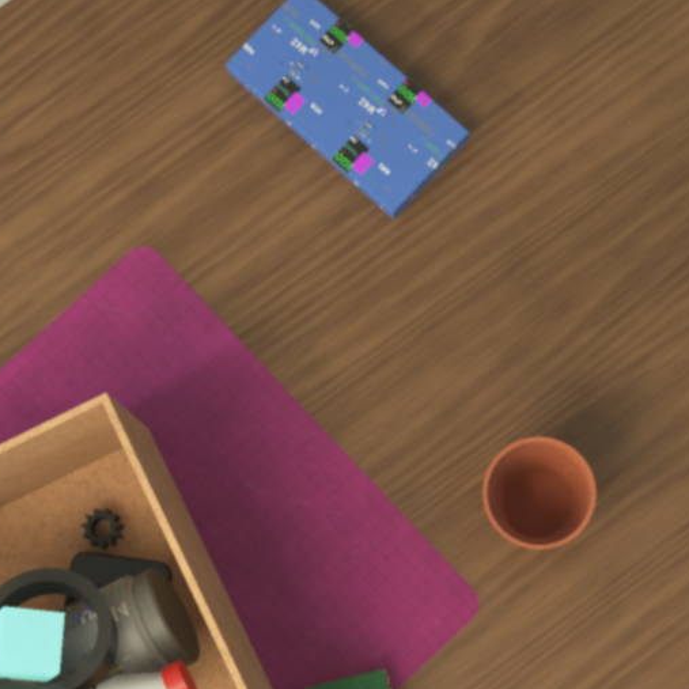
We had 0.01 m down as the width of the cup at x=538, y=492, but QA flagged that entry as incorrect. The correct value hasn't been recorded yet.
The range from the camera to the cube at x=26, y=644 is 1.32 m.
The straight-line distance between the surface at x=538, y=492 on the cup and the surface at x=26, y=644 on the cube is 0.4 m.
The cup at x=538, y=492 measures 0.08 m across.
